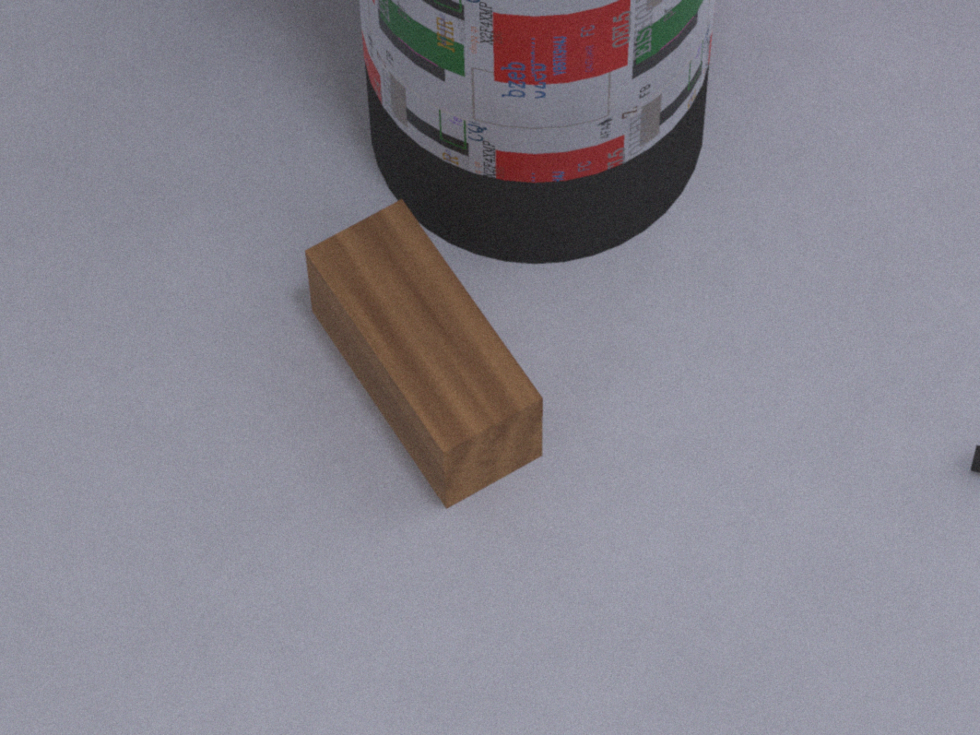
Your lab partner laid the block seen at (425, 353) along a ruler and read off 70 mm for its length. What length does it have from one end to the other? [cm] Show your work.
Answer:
True size ≈ 7.0 cm (from the question)
So the length is 7.0 cm.
